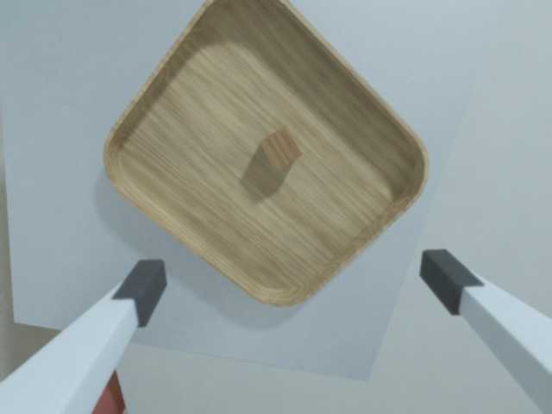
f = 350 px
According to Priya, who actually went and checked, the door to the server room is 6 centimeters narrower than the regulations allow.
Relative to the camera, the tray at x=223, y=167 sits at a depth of 29 centimeters.
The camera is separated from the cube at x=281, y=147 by 26 centimeters.
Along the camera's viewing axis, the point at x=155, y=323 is 34 centimeters out.
